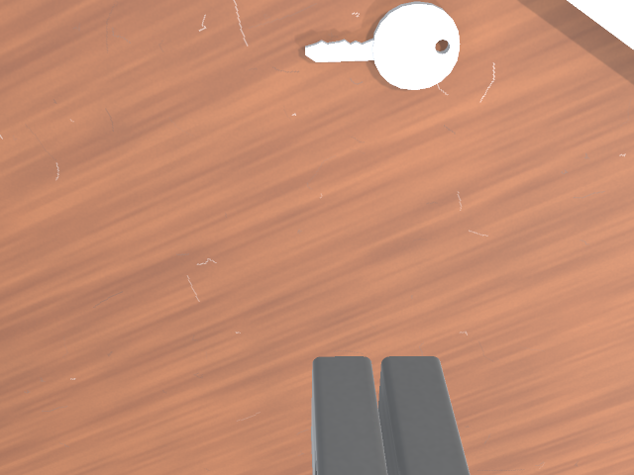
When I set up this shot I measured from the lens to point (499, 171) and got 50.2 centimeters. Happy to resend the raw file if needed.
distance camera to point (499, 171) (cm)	50.2
